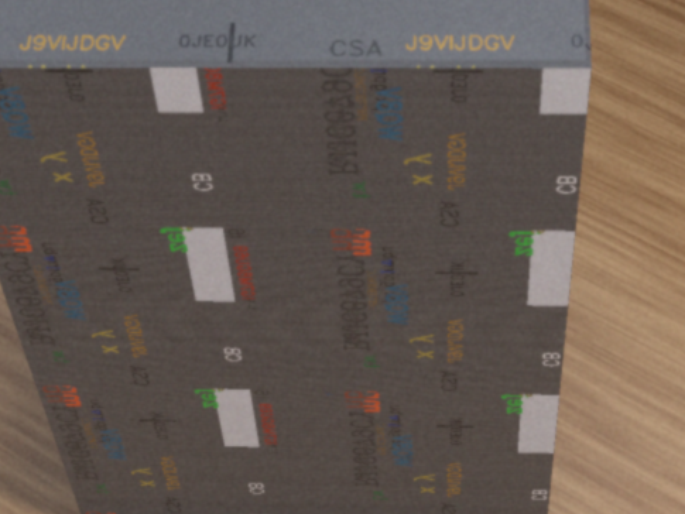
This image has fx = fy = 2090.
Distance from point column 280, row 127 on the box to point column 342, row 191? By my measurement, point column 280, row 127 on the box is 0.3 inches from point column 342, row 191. 0.3 inches
